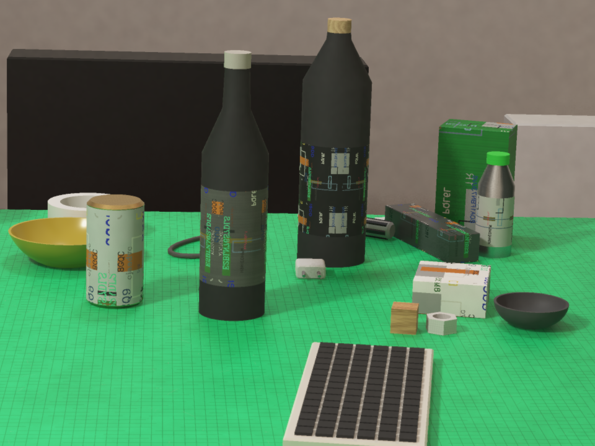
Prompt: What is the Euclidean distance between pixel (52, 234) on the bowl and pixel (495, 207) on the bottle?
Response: 0.57 meters.

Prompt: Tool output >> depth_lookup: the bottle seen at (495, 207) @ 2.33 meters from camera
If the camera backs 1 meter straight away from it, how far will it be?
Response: 3.33 meters.

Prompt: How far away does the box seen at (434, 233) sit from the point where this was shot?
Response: 2.34 meters.

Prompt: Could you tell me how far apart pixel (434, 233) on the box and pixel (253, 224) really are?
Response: 0.4 meters.

